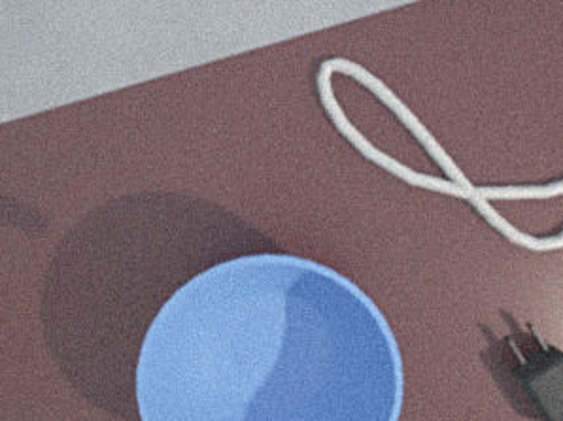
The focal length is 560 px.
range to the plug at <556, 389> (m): 0.27
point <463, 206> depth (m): 0.28
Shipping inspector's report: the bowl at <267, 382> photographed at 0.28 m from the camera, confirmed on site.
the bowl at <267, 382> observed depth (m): 0.28
